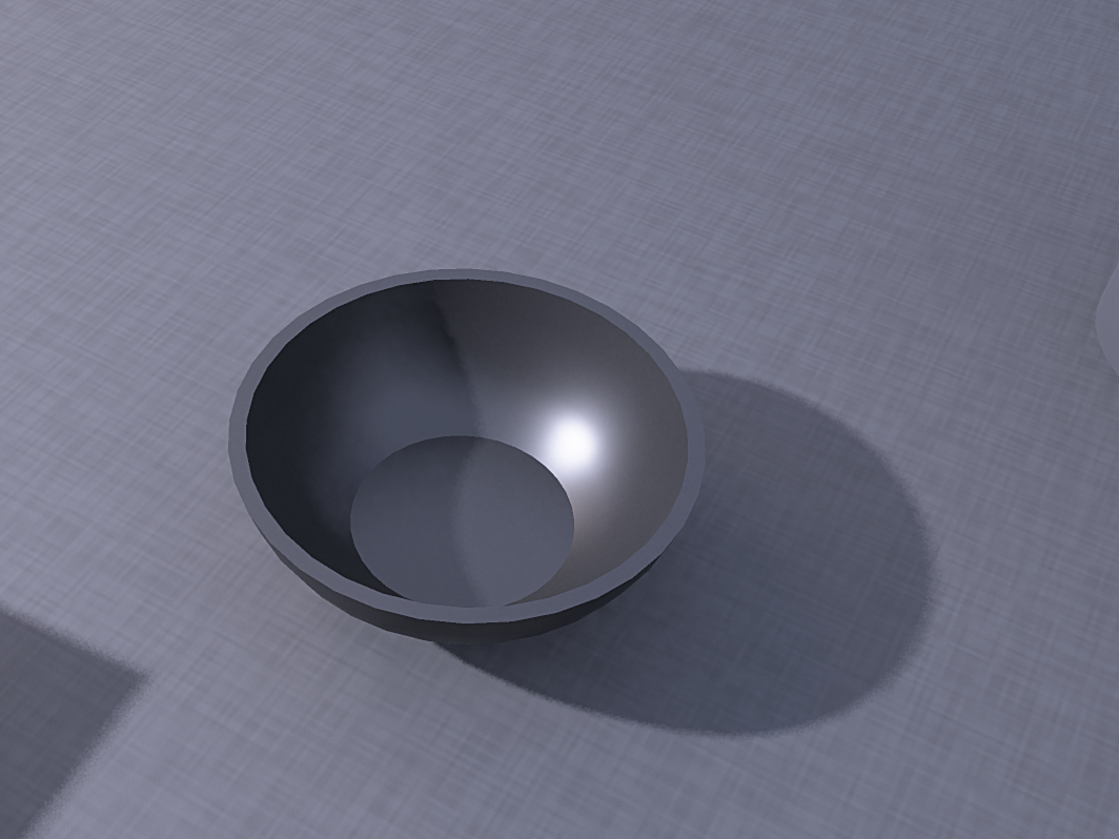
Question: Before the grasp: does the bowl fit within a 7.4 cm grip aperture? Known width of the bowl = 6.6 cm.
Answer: yes

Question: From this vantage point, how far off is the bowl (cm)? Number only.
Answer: 22.7

